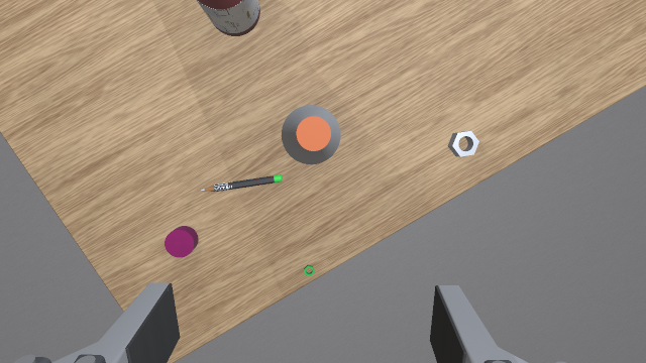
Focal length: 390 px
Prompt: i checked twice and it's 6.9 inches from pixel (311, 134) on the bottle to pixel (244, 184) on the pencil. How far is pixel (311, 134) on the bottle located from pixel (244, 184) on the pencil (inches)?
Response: 6.9

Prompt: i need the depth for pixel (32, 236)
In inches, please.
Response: 39.6

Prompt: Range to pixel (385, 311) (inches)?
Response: 43

